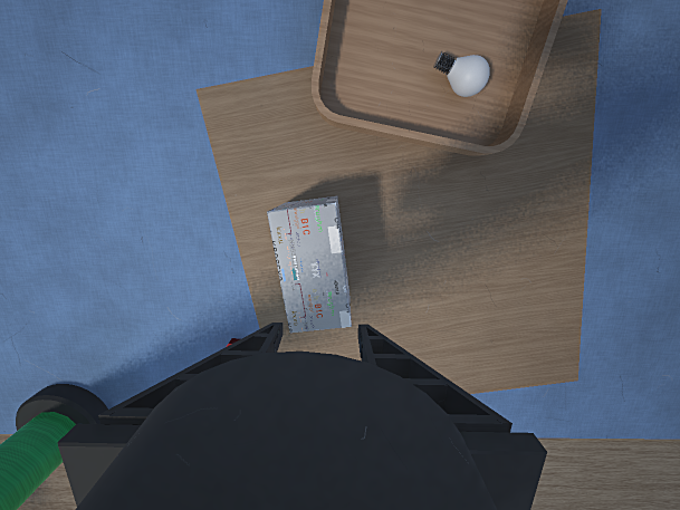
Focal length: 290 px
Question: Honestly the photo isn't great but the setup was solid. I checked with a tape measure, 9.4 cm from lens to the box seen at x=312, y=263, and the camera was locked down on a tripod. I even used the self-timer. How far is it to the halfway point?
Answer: That would be 4.7 cm.

